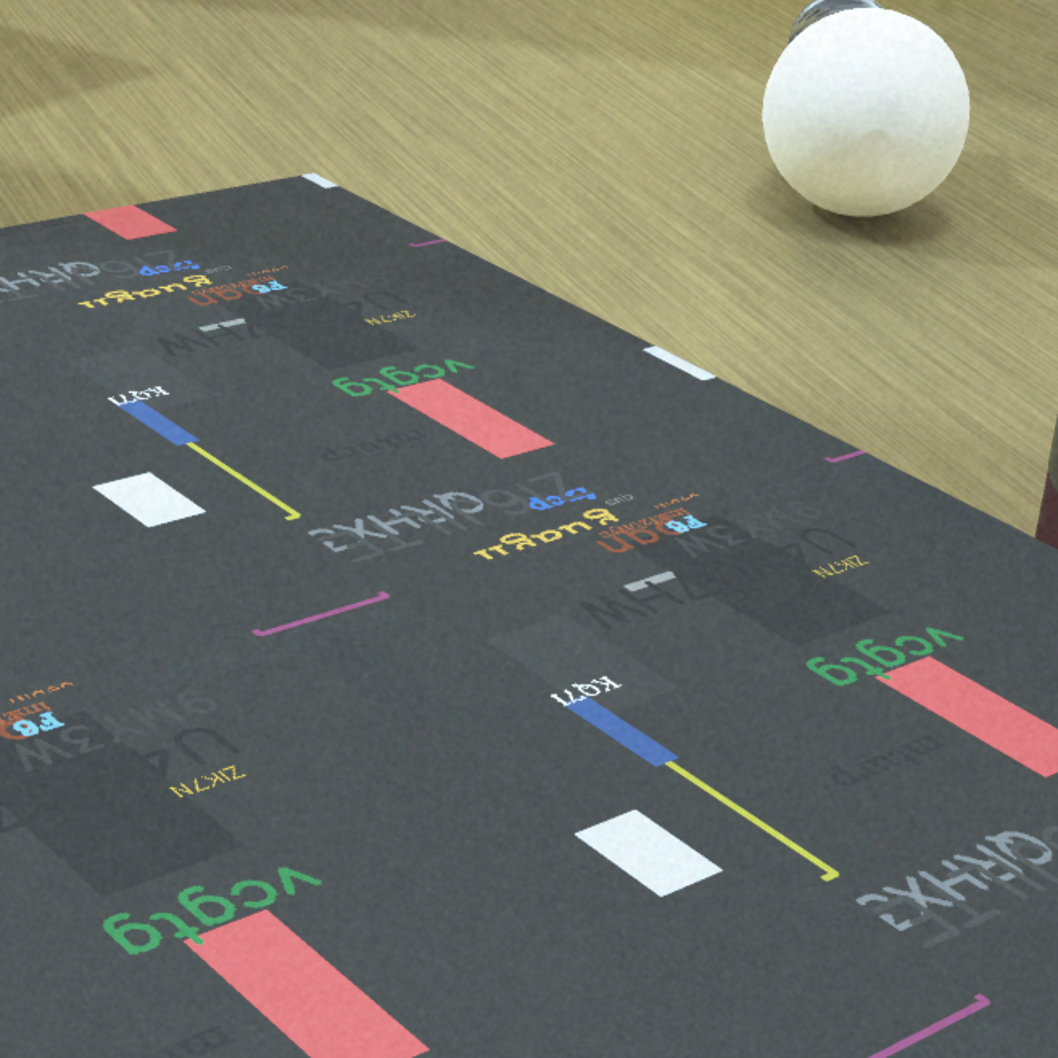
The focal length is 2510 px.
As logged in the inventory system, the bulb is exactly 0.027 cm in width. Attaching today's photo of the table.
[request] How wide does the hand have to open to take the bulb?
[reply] About 0.027 m, going by the photo. Is 0.027 cm a typo?
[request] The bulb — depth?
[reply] 0.335 m.
